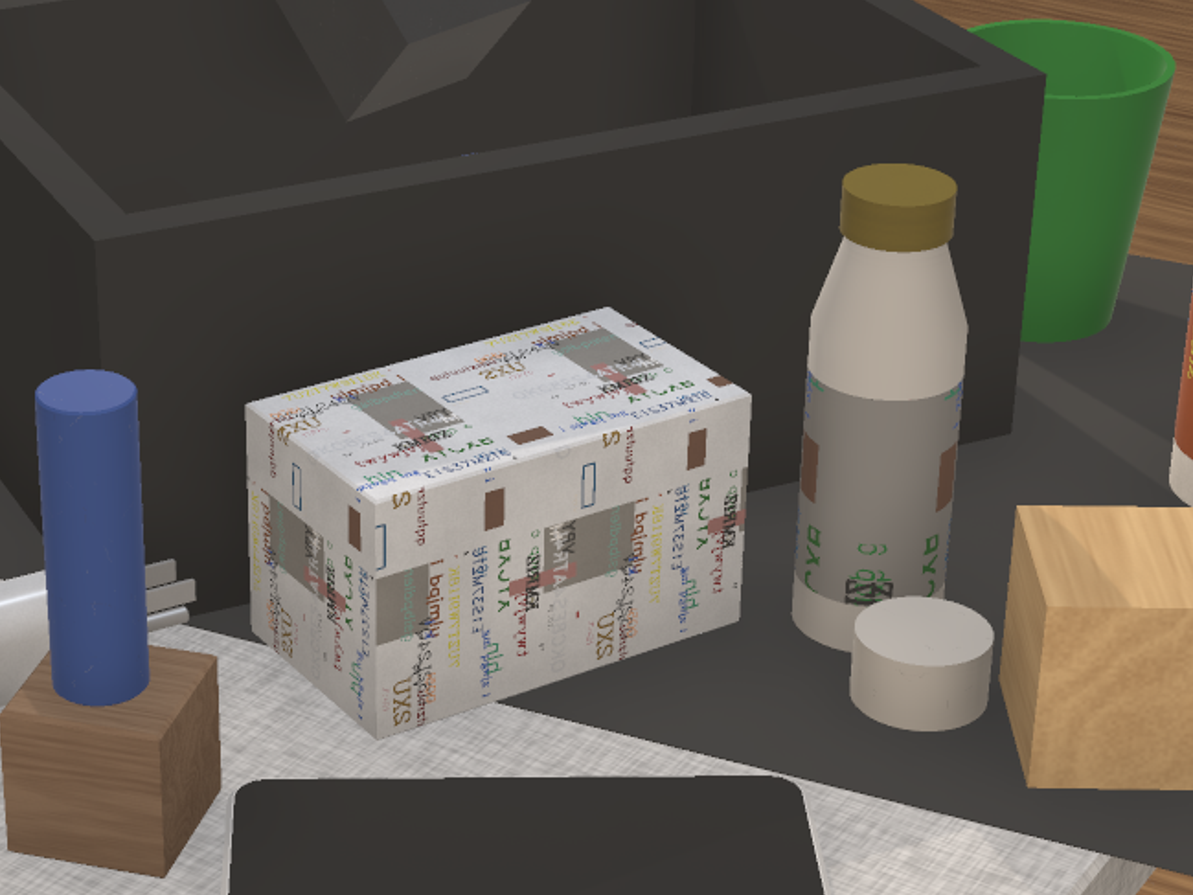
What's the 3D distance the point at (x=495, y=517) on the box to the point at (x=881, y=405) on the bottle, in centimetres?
10.9 cm.
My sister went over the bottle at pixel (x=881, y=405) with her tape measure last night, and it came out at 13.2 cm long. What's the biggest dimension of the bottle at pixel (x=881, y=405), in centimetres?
13.2 cm.
